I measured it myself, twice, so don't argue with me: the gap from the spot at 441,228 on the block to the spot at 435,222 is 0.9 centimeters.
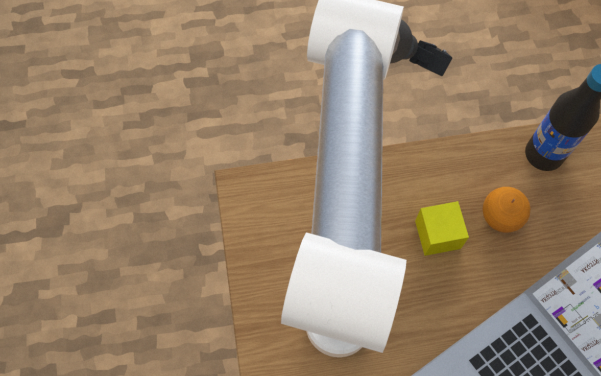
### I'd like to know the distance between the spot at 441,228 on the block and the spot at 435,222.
0.9 centimeters

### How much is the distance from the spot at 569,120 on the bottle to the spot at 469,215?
15.8 centimeters

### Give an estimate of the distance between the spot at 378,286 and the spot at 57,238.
120.1 centimeters

